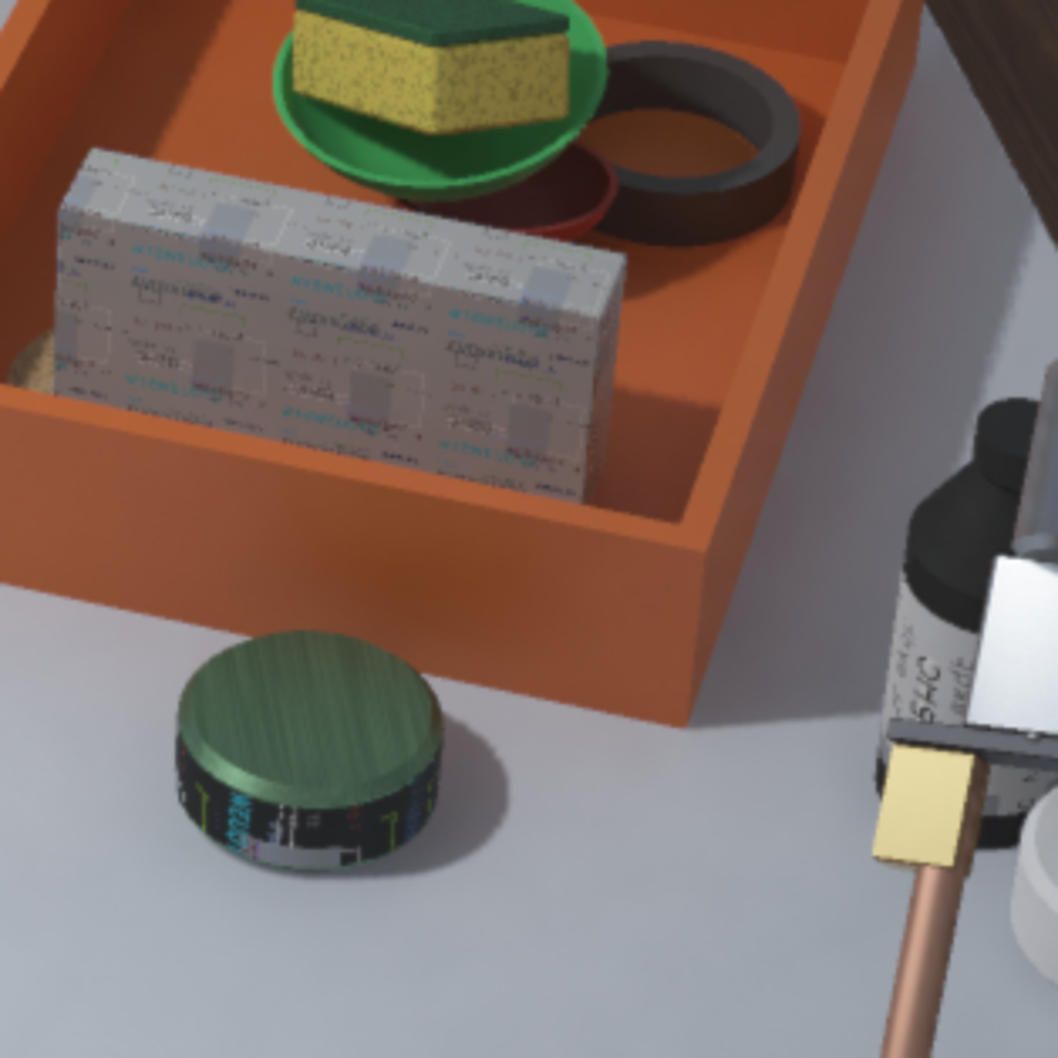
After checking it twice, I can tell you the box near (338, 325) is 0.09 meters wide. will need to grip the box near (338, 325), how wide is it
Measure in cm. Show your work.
Real span ≈ 9.0 cm (from the question)
So the width is 9.0 cm.
